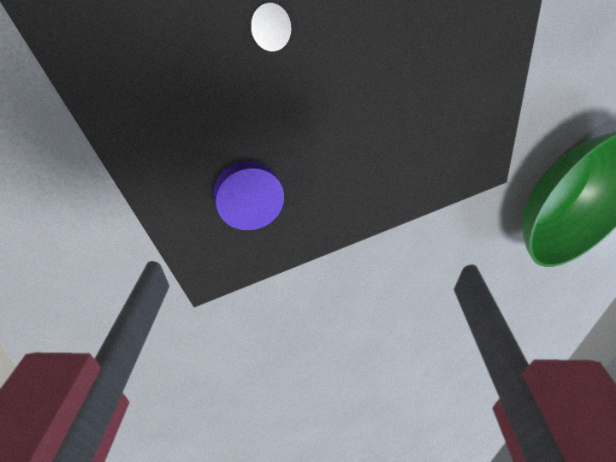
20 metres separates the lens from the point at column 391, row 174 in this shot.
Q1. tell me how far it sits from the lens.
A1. 20 metres can't be right. It looks like about 0.235 metres.

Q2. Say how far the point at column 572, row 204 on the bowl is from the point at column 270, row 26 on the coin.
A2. 0.339 metres

